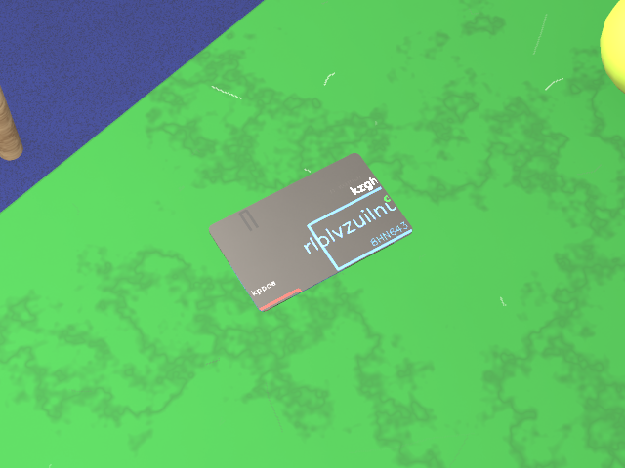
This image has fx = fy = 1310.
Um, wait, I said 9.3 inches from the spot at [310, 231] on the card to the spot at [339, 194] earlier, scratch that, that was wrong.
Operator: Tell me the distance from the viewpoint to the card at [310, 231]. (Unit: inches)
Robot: Roughly 25 inches.
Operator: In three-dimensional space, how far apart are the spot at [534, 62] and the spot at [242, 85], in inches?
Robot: Roughly 6 inches.
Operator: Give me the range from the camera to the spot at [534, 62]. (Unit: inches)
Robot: Roughly 26.9 inches.
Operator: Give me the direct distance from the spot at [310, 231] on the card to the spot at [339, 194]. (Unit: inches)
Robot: Roughly 1 inch.
